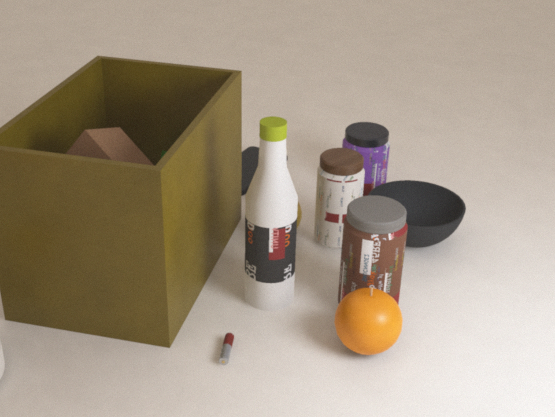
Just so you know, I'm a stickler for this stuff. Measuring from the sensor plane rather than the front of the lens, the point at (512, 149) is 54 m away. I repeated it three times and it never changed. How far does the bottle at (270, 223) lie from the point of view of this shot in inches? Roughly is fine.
It's roughly 35 inches from the lens.

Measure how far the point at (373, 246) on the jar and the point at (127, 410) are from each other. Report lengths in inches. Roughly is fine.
12 inches or so.

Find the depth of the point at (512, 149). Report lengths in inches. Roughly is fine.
That 54 m doesn't fit this picture. I'd estimate 54 inches.

